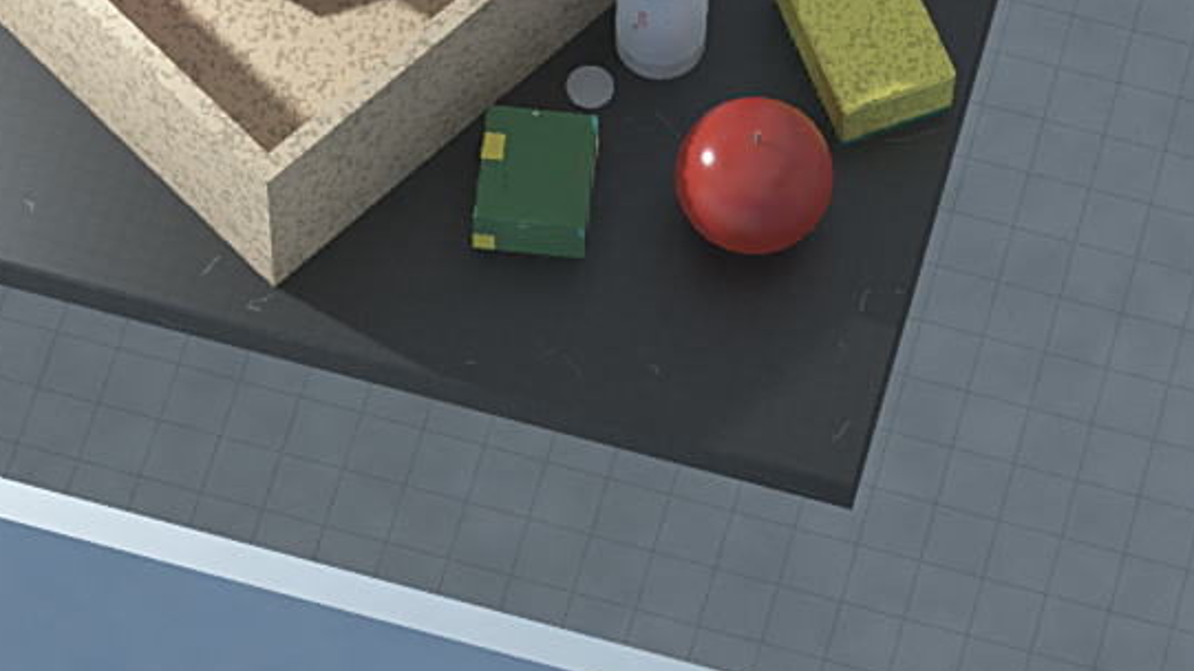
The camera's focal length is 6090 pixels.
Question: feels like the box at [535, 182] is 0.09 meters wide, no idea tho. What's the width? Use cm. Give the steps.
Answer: Distance ≈ 320.2 cm
Edges: (480, 175), (592, 187)
Apparent size = sqrt((592 - 480)^2 + (187 - 175)^2) = 113 px
Real size = distance * apparent size / focal length = 320.2 * 113 / 6090 = 5.9 cm
